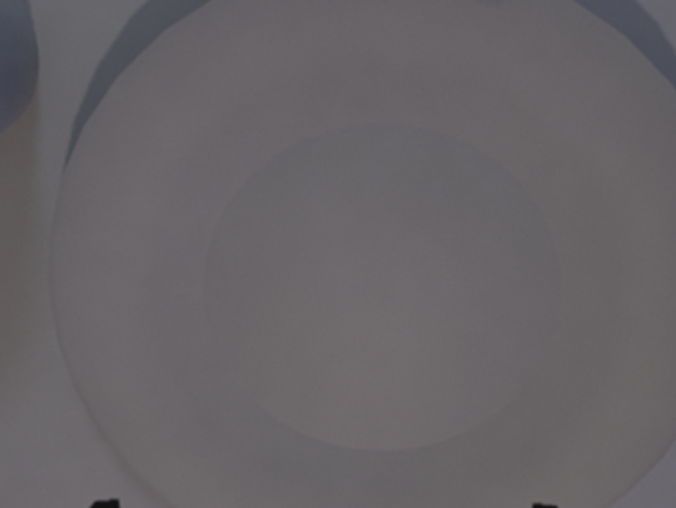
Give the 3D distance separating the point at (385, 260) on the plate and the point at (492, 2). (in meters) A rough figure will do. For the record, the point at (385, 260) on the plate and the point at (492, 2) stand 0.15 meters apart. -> 0.15 meters, as you mentioned.
